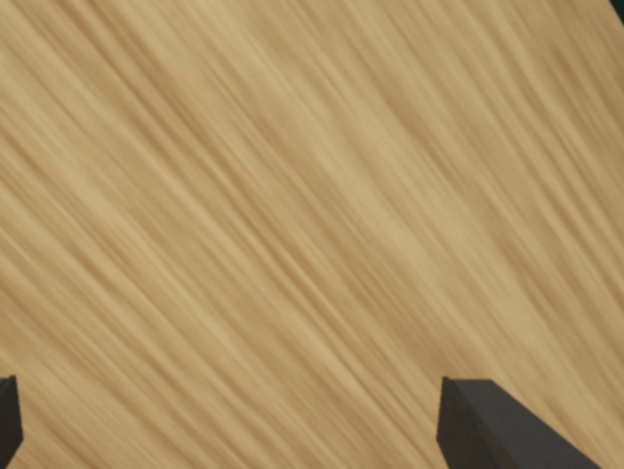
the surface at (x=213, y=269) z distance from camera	181 millimeters
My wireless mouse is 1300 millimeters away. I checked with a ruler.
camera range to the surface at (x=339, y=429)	202 millimeters
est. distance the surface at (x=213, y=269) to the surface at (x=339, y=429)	71 millimeters
